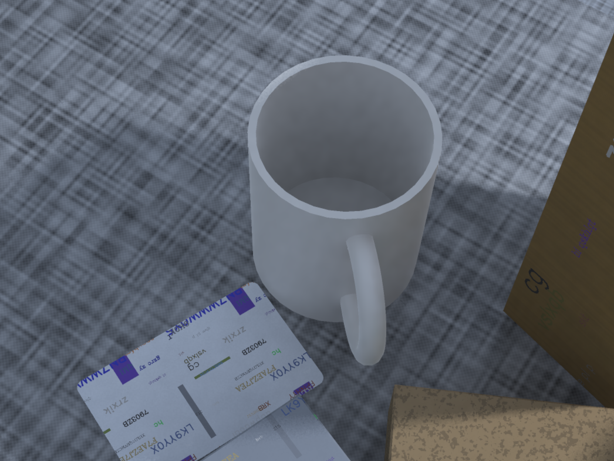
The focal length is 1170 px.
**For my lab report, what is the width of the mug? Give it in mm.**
roughly 69mm

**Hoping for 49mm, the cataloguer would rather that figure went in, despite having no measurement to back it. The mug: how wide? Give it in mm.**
roughly 69mm

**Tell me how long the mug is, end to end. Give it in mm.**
roughly 110mm

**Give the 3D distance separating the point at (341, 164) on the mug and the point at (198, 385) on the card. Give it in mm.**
roughly 113mm

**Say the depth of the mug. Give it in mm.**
roughly 504mm

